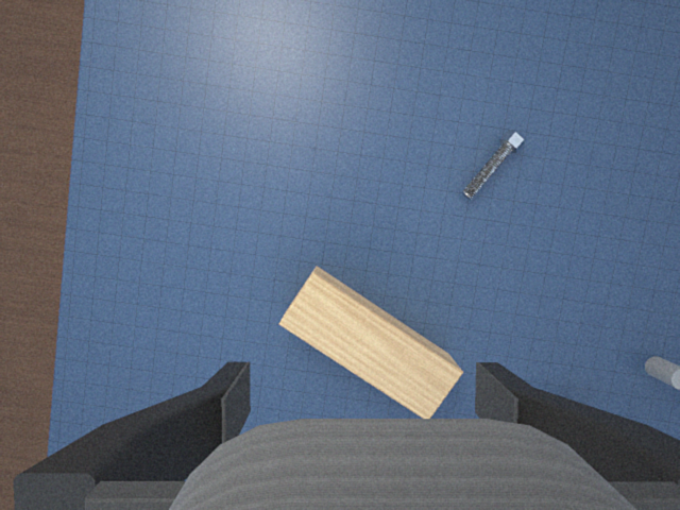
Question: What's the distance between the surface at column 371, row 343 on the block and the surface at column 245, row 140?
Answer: 15.4cm.

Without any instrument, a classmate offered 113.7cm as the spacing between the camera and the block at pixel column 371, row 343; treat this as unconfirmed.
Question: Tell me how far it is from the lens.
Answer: 24.7cm.

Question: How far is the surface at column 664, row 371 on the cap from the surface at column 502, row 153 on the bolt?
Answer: 17.9cm.

